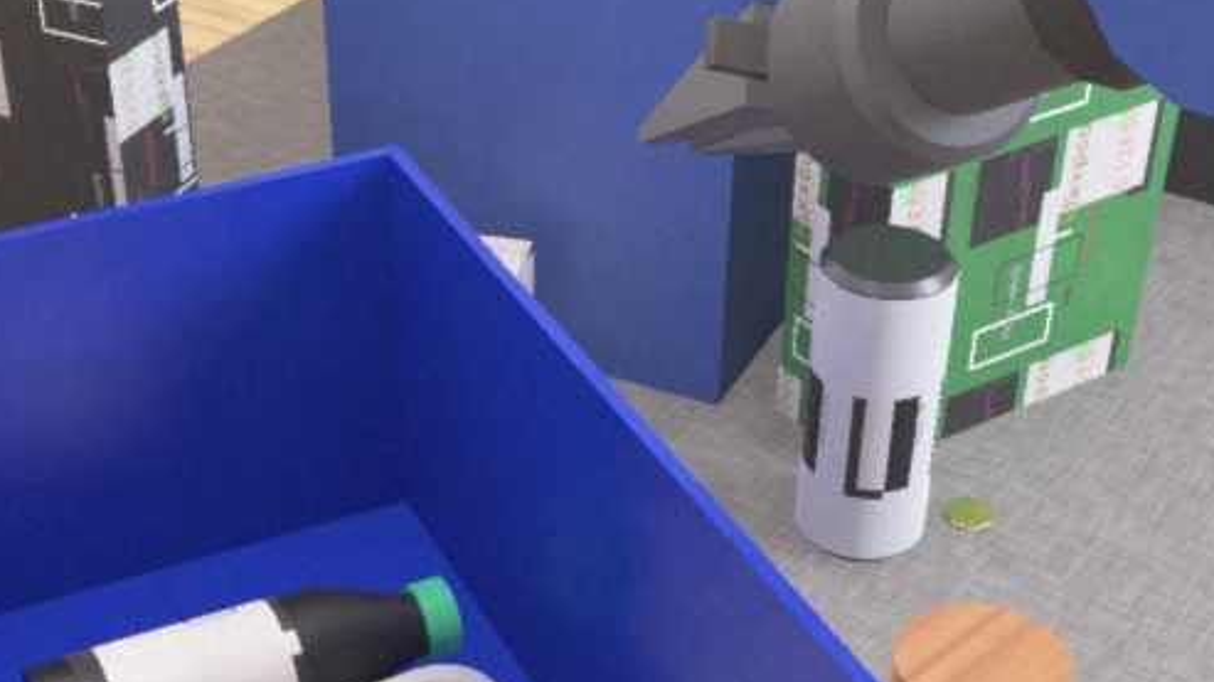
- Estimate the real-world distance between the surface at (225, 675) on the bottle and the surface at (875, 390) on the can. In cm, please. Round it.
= 27
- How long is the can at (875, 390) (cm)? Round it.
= 14
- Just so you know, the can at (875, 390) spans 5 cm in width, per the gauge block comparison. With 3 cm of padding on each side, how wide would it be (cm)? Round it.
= 11
